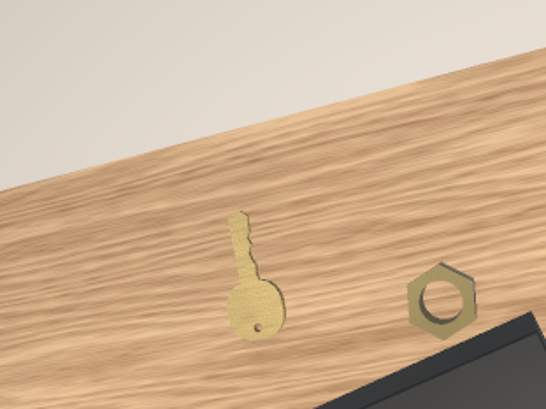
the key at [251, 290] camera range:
283 mm.
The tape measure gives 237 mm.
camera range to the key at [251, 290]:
237 mm.
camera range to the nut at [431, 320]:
208 mm.
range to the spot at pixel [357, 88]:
229 mm.
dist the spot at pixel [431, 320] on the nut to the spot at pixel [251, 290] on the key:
66 mm.
